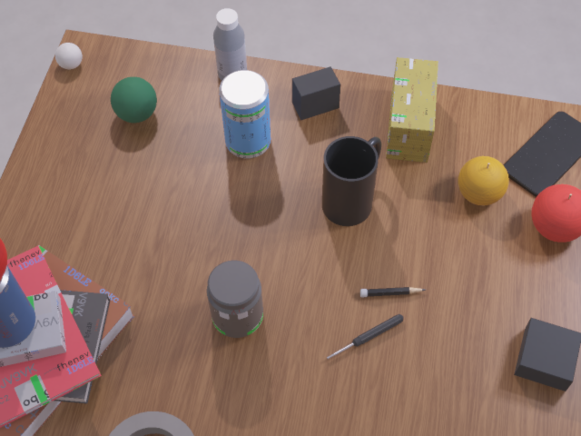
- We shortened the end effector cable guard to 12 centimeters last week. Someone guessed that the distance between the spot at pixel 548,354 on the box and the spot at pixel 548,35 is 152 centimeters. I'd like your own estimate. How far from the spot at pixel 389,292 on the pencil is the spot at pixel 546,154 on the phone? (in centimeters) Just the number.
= 32
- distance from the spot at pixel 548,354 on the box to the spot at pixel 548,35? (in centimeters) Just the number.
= 157.9
